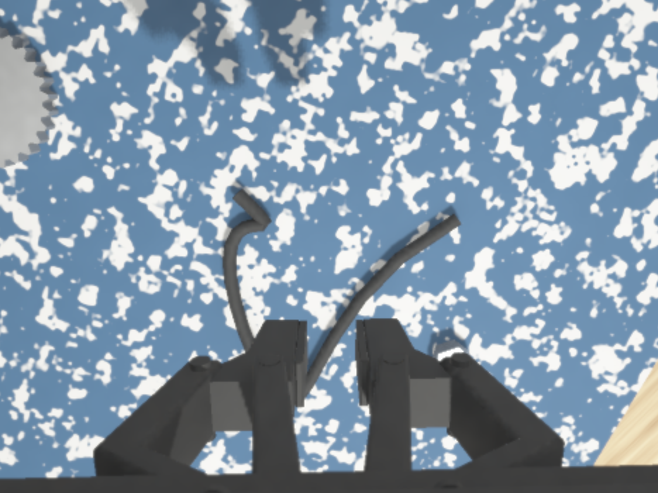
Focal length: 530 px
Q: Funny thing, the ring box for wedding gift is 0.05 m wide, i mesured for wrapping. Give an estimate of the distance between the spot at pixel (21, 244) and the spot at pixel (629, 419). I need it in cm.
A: About 29.9 centimetres.
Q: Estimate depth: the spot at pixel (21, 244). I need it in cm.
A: About 23.6 centimetres.
